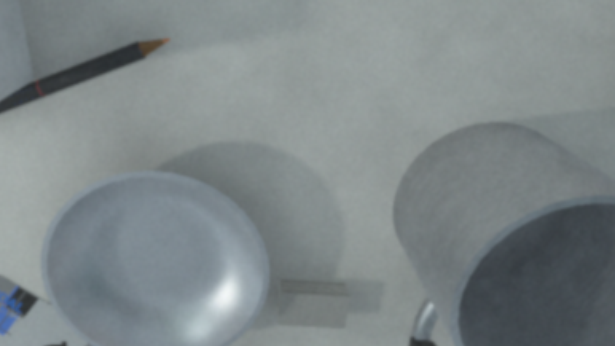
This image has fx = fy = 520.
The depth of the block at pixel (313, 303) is 282 millimetres.
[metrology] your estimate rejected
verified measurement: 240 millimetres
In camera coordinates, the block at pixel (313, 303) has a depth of 240 millimetres.
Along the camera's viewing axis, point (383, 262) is 248 millimetres out.
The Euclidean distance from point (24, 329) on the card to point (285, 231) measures 137 millimetres.
